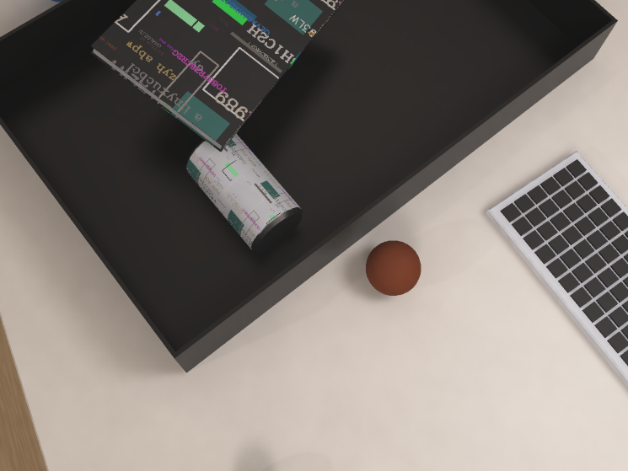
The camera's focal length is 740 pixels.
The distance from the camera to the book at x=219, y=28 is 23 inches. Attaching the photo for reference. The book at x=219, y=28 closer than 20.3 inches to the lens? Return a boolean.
false
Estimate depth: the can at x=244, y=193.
That's 22.1 inches.
